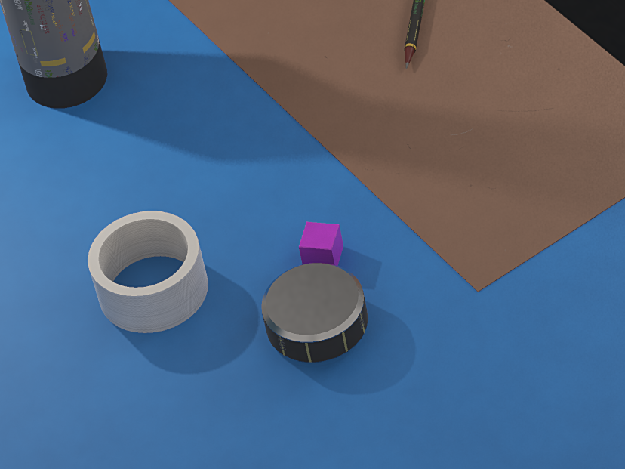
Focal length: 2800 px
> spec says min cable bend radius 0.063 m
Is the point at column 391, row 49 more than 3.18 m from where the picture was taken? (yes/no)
no
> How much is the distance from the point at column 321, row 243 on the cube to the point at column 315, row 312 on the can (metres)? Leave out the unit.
0.08
